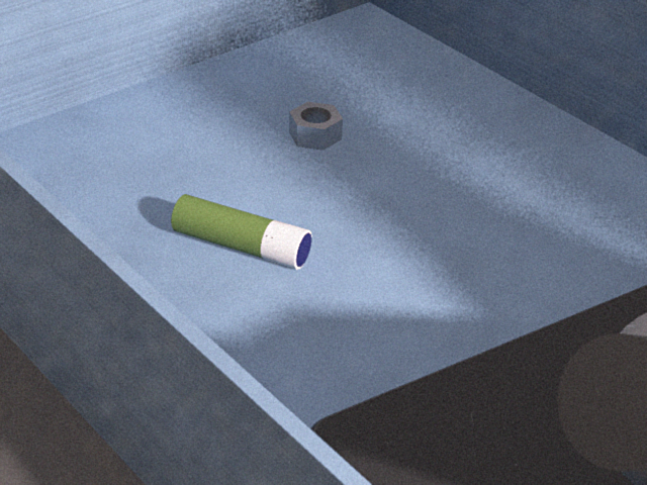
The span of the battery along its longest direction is 0.051 m.
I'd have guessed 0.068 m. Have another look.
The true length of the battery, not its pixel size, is 0.051 m.
